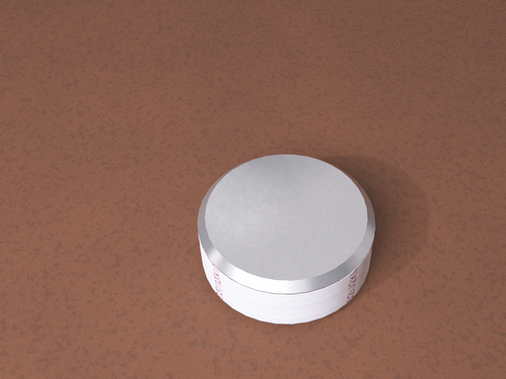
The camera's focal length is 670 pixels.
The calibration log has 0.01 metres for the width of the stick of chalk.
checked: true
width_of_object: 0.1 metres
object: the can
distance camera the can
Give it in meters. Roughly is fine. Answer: 0.38
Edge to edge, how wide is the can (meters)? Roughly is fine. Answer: 0.1
